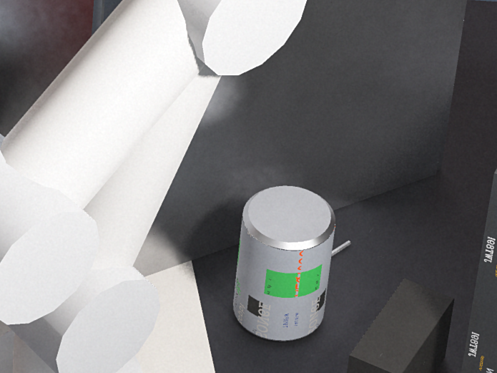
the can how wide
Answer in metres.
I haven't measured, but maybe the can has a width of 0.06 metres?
0.07 metres
